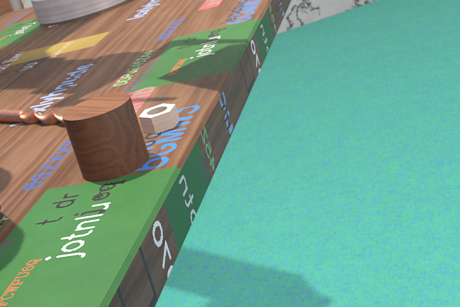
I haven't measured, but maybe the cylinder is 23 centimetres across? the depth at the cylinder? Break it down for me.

Actual size ≈ 3.6 cm
Edges: (73, 148), (139, 126)
Apparent size = √((139 - 73)² + (148 - 126)²) = 70 px
Focal length ≈ 840 px
Depth = focal length × actual size / apparent size = 840 × 3.6 / 70 = 43.2 cm
